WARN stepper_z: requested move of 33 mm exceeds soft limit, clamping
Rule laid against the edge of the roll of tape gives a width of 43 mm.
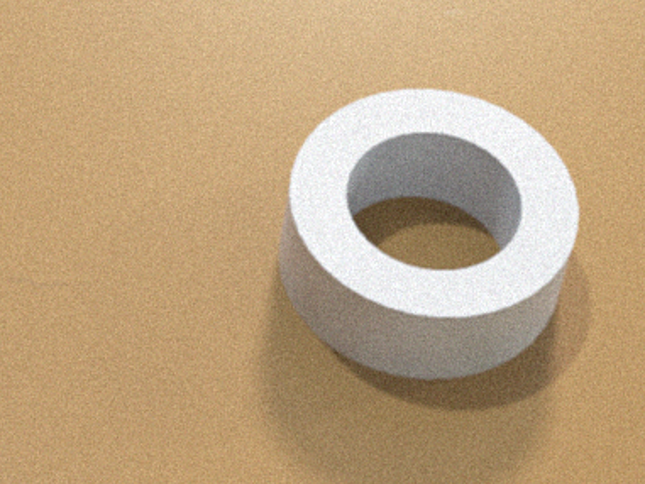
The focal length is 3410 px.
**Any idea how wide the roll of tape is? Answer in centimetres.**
4.3 centimeters.

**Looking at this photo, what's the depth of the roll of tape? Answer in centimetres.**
53.7 centimeters.

